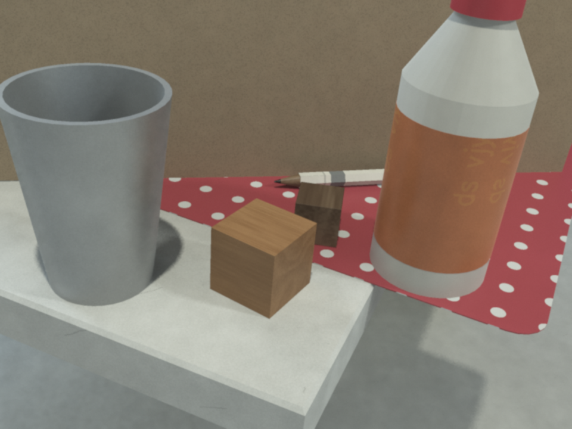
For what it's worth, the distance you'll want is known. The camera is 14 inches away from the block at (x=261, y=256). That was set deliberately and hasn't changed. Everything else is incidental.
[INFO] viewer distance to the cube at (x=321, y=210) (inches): 17
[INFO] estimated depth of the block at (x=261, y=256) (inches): 14
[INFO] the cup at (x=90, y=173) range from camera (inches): 12
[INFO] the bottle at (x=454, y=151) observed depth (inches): 14
